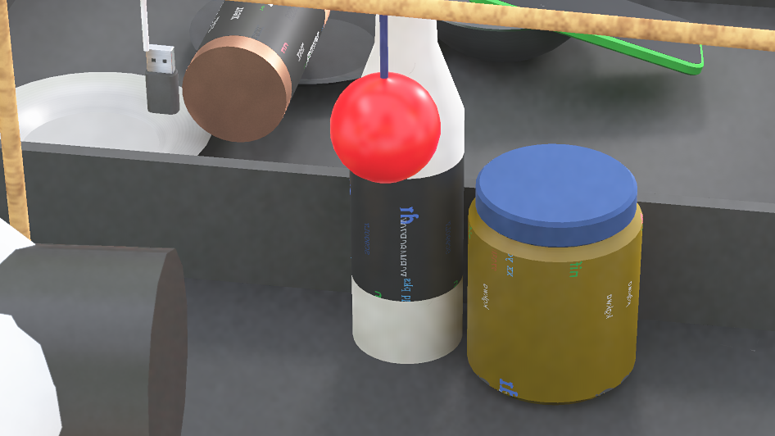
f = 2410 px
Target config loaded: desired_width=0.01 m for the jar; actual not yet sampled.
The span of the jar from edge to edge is 0.09 m.
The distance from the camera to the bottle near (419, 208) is 1.24 m.
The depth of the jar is 1.21 m.
